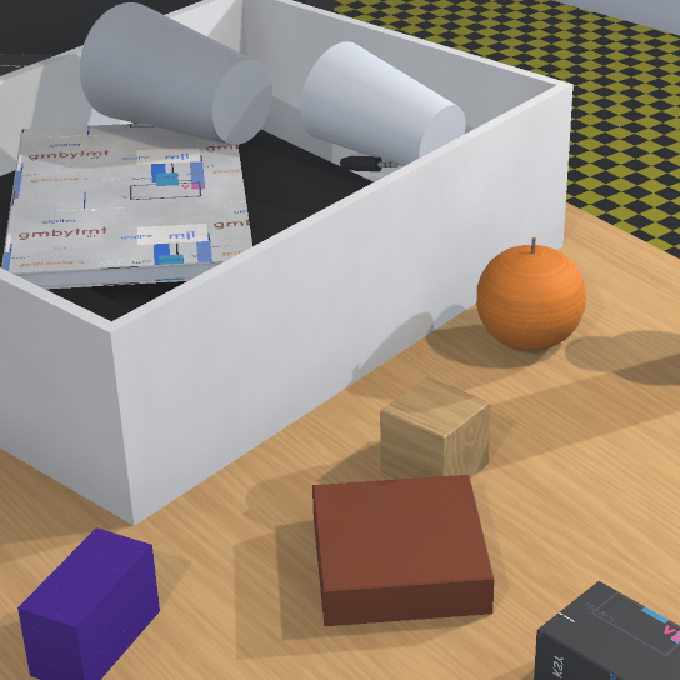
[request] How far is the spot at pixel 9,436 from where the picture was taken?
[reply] The depth is 34.6 inches.
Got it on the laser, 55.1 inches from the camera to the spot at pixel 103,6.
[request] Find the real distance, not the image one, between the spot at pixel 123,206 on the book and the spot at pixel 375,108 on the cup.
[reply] It comes to 6.8 inches.
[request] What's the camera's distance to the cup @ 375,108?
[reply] It's 39 inches away.
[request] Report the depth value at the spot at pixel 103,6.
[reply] 55.1 inches.
